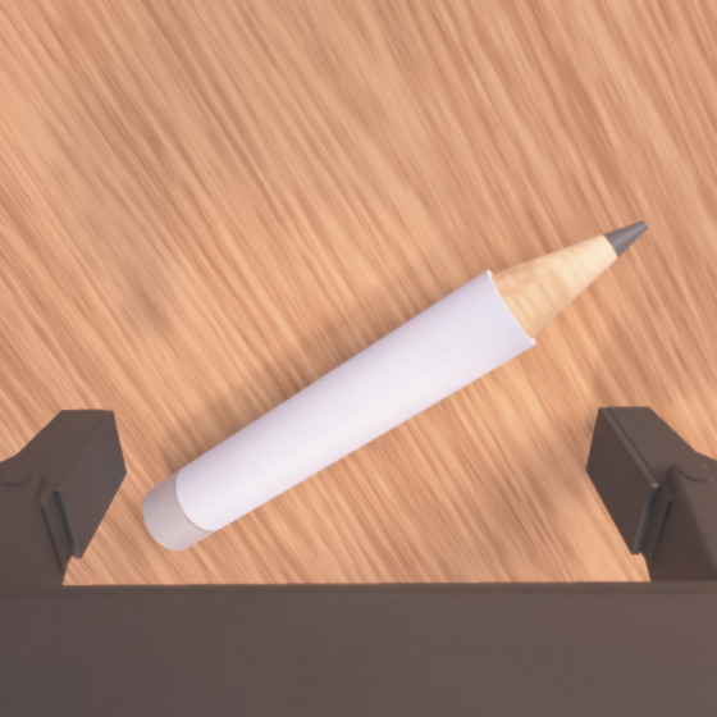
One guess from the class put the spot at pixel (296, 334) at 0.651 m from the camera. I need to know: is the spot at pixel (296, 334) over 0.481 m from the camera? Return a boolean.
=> False
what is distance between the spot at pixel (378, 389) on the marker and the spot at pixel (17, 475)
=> Estimated: 0.069 m.
